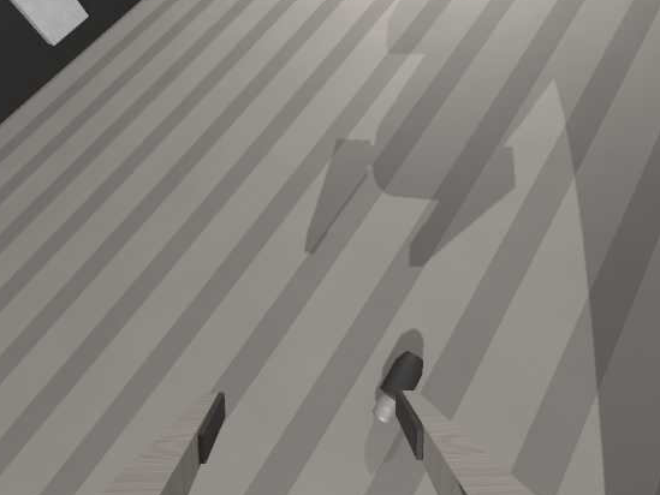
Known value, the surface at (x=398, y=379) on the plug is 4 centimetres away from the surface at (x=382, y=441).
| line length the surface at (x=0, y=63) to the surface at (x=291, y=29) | 272 centimetres |
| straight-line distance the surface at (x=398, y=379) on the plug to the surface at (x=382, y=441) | 4 centimetres |
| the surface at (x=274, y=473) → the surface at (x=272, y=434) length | 2 centimetres |
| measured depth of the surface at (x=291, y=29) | 40 centimetres |
